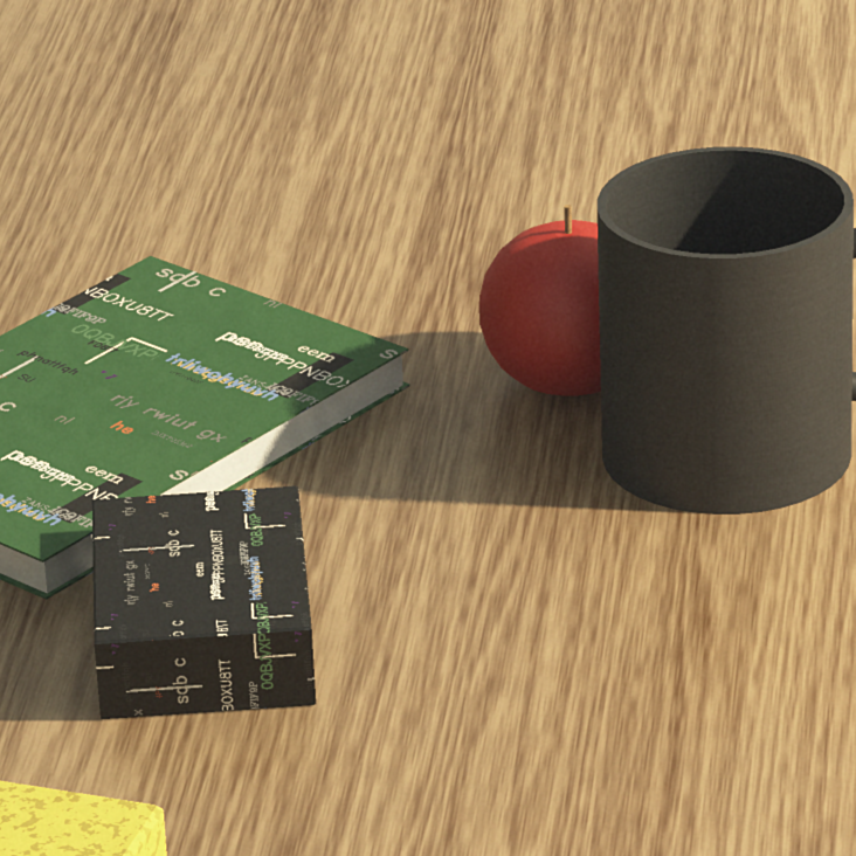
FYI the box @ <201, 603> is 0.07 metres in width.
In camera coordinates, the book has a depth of 1.66 metres.
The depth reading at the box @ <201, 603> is 1.52 metres.
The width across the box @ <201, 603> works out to 0.07 metres.
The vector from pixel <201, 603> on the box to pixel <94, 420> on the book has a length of 0.16 metres.
